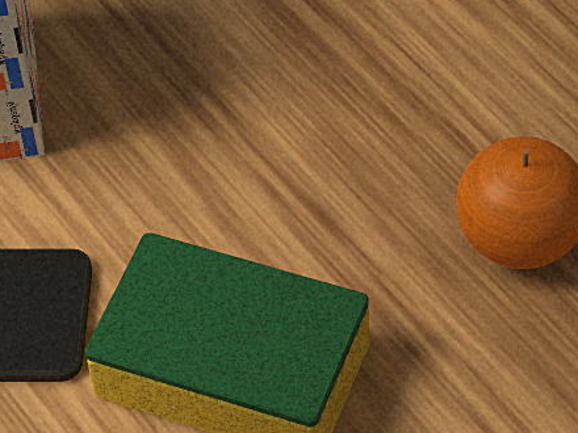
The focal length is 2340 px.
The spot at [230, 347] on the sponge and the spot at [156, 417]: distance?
approximately 2.2 in
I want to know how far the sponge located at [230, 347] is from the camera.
approximately 41.7 in
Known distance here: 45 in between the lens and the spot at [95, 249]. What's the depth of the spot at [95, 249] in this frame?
45 in
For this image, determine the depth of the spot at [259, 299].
approximately 42.3 in
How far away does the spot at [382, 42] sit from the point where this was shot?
approximately 47.8 in
